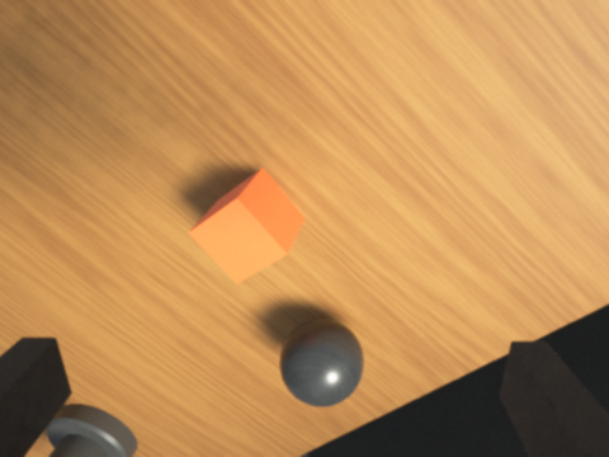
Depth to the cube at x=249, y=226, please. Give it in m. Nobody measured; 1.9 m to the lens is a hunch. Looks like 0.229 m.
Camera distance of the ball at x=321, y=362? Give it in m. 0.259 m.
